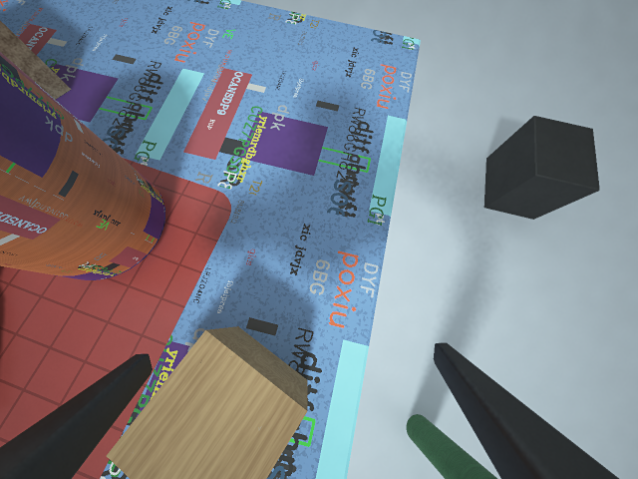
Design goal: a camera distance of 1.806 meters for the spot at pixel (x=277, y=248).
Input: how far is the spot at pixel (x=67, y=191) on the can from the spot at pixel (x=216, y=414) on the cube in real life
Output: About 0.104 meters.
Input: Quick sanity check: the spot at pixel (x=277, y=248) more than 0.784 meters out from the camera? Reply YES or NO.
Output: NO.
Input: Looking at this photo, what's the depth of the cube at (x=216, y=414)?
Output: About 0.094 meters.
